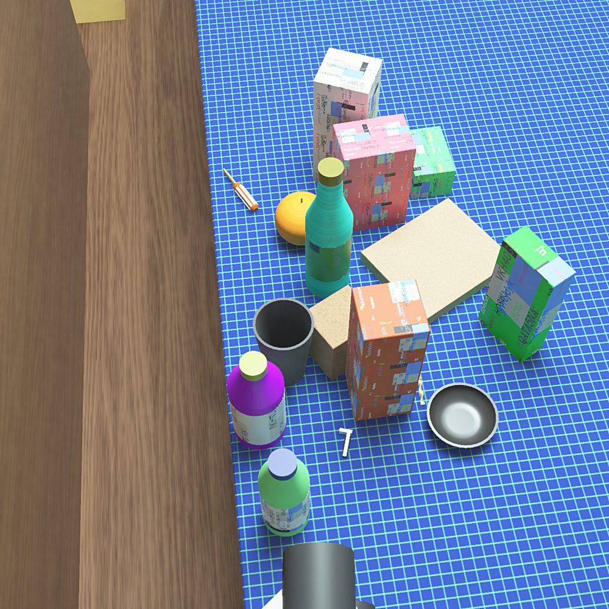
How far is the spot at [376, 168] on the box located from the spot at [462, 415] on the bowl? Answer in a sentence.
Measured point to point, the spot at [376, 168] on the box and the spot at [462, 415] on the bowl are 33.6 centimeters apart.
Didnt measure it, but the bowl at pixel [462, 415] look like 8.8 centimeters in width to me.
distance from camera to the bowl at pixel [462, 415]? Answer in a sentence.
The bowl at pixel [462, 415] has a depth from the camera of 104.9 centimeters.
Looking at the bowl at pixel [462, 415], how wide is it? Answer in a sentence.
For the bowl at pixel [462, 415], the width is 8.6 centimeters.
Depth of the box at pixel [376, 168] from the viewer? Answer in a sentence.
Measured from the camera, the box at pixel [376, 168] is 110.4 centimeters away.
